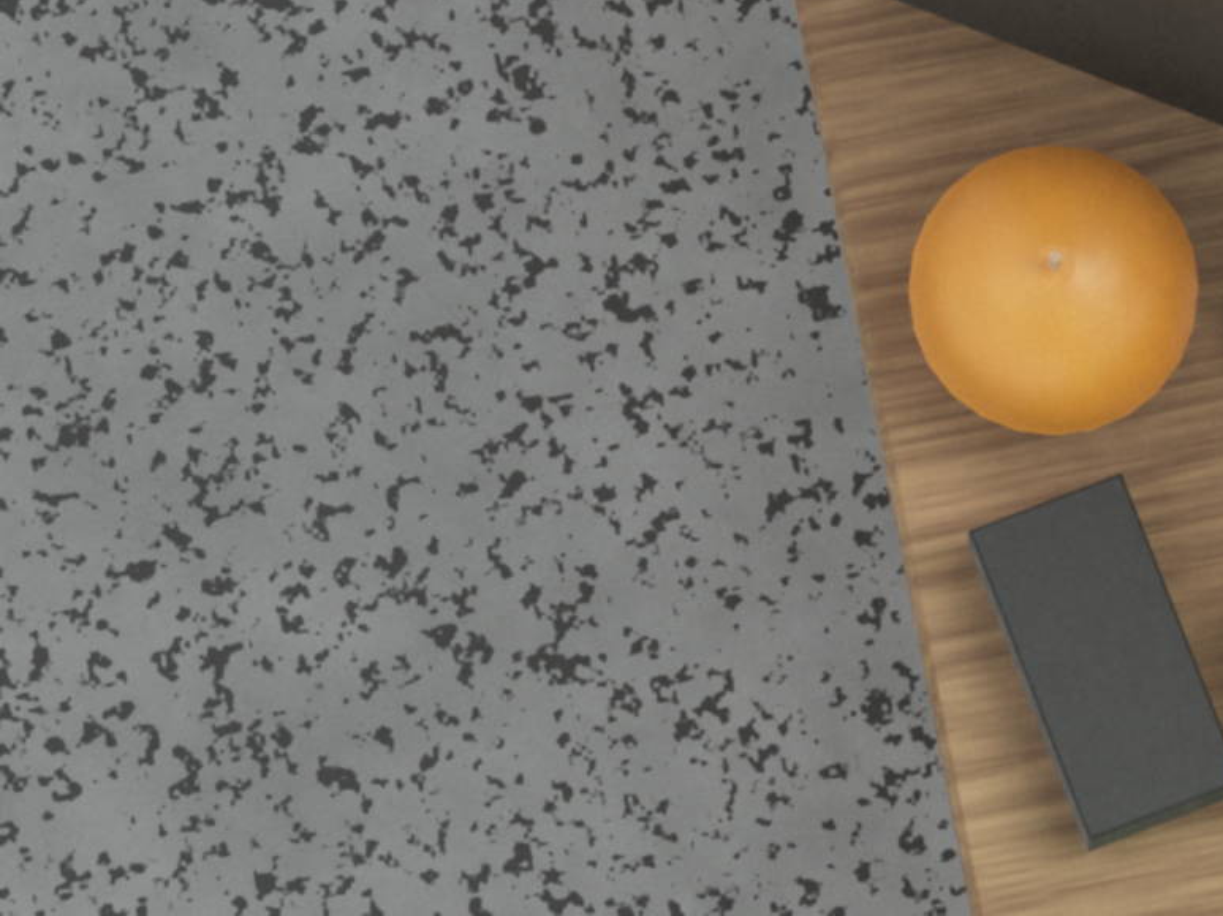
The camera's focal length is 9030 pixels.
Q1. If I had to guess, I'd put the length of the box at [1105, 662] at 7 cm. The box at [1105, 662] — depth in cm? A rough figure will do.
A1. 199 cm

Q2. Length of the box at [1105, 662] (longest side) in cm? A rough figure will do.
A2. 8 cm

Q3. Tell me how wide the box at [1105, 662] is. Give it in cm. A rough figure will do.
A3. 4 cm

